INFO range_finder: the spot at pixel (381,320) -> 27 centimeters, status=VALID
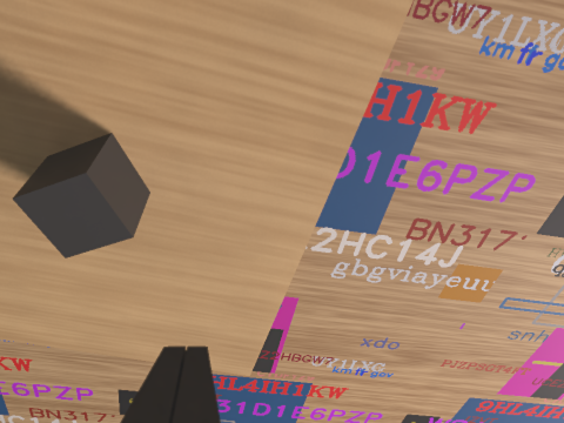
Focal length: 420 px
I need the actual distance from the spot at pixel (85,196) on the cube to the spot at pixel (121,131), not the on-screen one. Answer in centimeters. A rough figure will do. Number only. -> 4
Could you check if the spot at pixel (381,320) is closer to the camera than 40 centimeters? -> Yes
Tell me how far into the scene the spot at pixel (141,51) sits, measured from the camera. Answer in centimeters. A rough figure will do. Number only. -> 17
